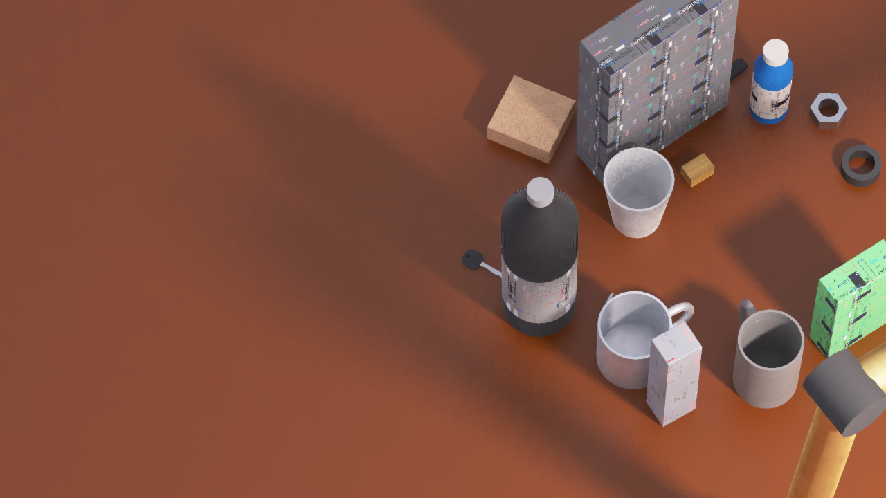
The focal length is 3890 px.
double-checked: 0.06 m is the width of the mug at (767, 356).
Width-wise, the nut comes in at 0.03 m.
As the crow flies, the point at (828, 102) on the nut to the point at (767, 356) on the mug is 0.27 m.
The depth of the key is 3.7 m.
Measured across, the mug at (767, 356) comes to 0.06 m.
